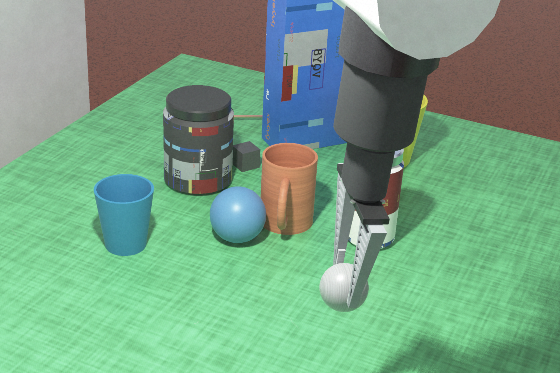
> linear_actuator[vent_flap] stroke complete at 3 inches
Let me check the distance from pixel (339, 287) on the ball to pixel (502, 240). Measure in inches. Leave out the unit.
17
